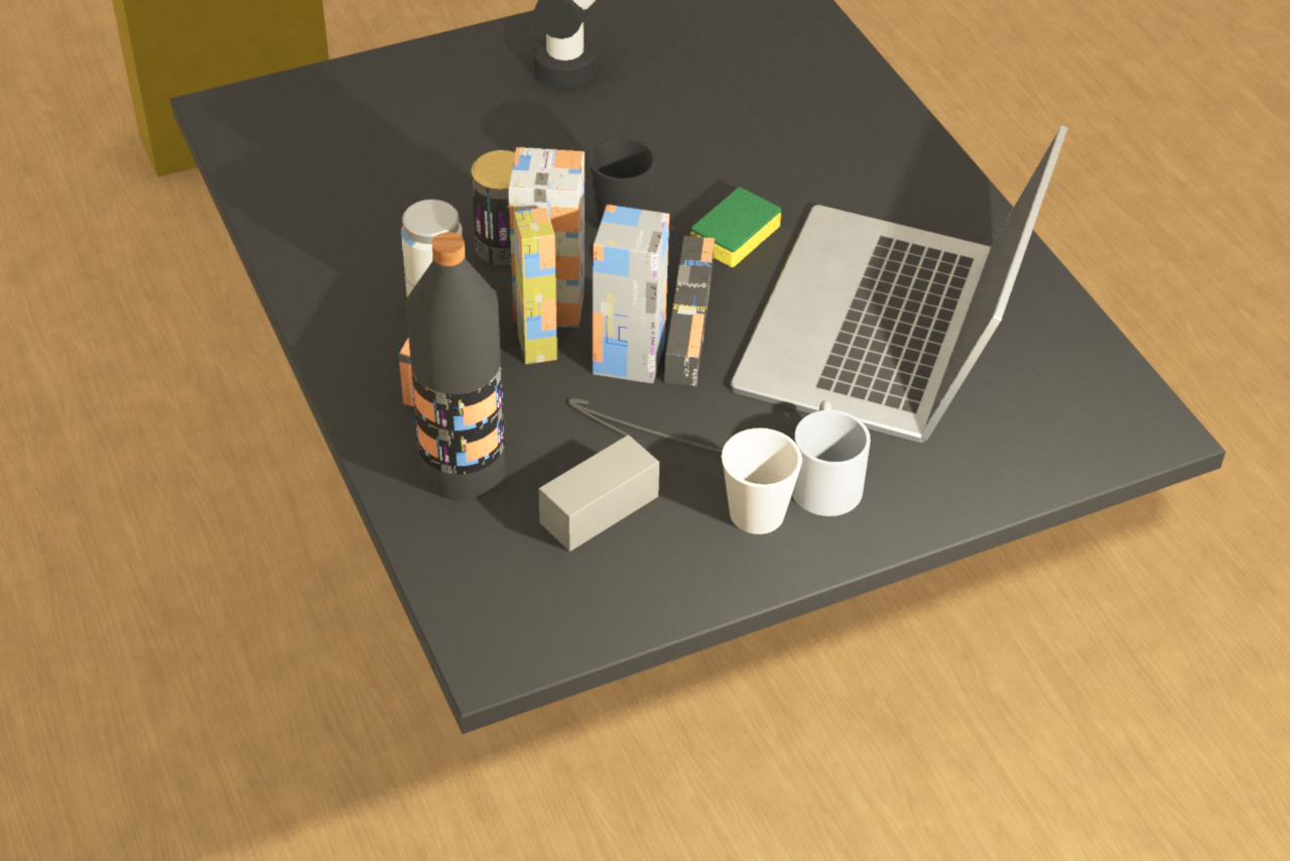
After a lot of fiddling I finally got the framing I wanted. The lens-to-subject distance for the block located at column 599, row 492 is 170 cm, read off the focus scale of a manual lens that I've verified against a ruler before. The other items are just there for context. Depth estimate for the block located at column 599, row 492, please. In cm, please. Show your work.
Distance = 170.0 cm (given)
No estimate is needed, so the answer is 170.0 cm.
